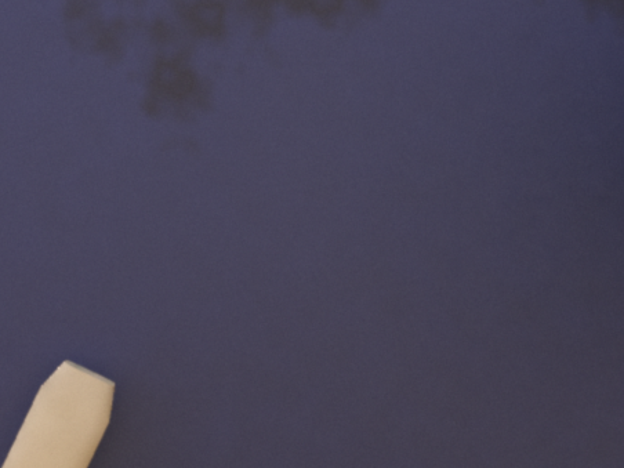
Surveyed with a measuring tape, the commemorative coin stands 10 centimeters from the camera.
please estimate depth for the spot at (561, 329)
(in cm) The spot at (561, 329) has a depth from the camera of 67.8 centimeters.
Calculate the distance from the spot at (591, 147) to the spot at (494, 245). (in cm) Taking depth into account, the spot at (591, 147) and the spot at (494, 245) are 2.4 centimeters apart.
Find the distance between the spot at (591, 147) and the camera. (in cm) The range from the camera to the spot at (591, 147) is 67.7 centimeters.
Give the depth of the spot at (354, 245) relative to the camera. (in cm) The range from the camera to the spot at (354, 245) is 67.6 centimeters.
